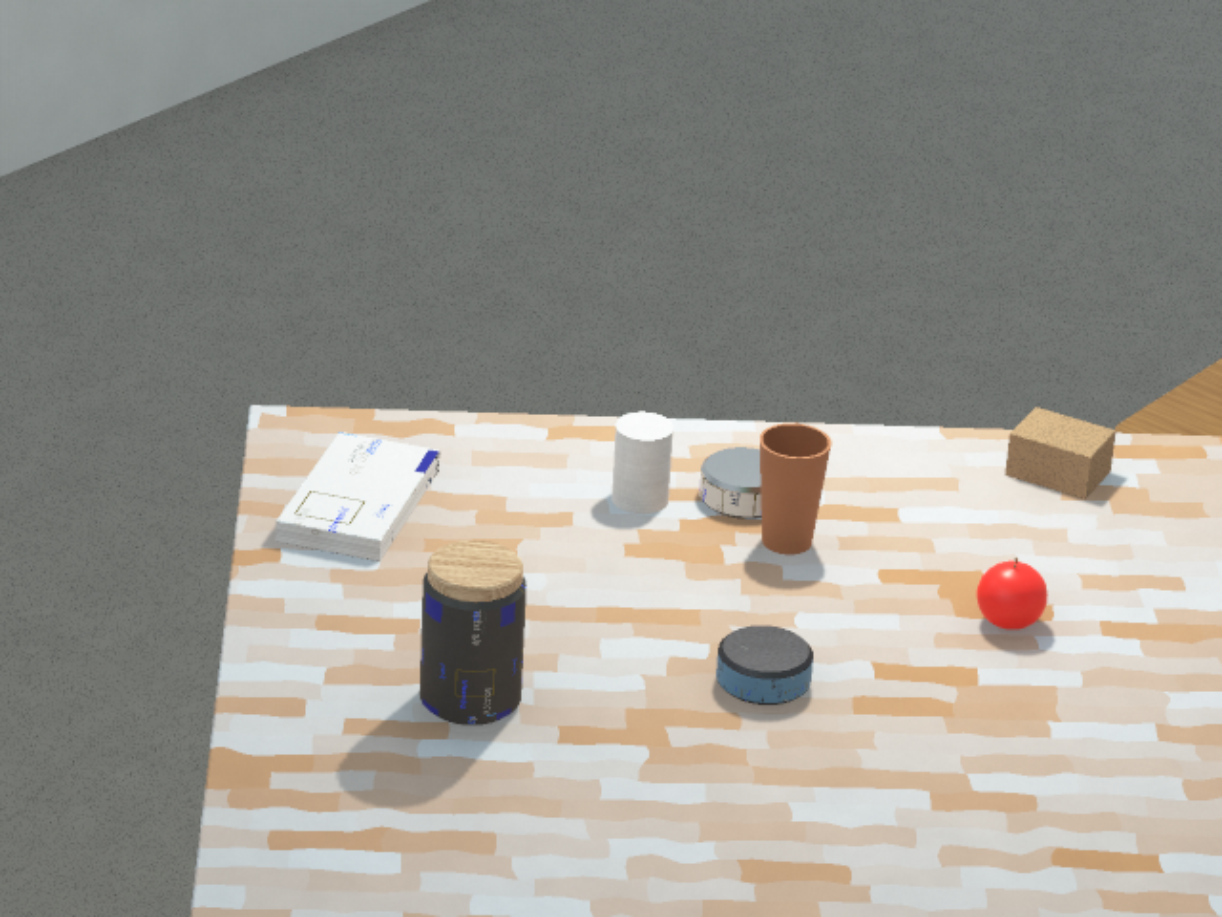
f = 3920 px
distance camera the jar 3.37 metres
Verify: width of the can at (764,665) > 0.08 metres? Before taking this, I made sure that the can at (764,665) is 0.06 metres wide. nope
